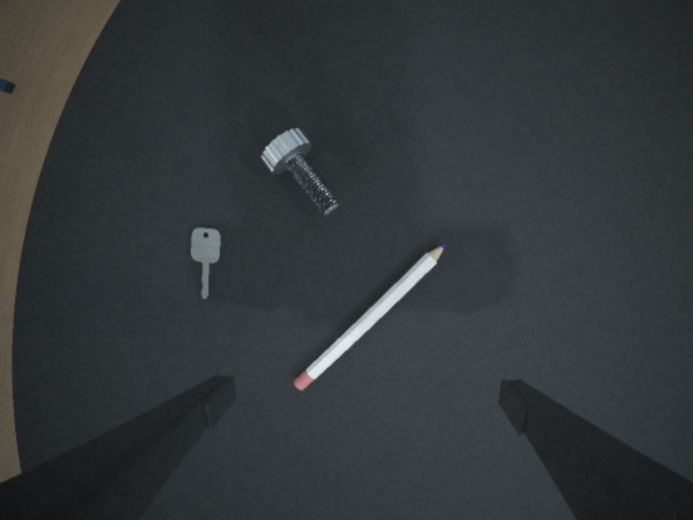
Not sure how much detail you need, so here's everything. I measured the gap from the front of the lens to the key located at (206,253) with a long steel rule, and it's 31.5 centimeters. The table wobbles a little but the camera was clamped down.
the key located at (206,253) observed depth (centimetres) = 31.5
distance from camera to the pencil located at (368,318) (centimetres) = 29.8
